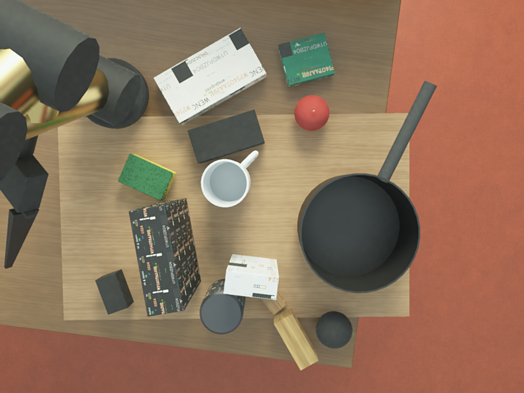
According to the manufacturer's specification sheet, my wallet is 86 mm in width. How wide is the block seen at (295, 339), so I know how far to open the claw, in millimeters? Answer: It's about 40 mm across.
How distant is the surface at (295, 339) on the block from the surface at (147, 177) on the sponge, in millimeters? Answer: Roughly 395 mm.
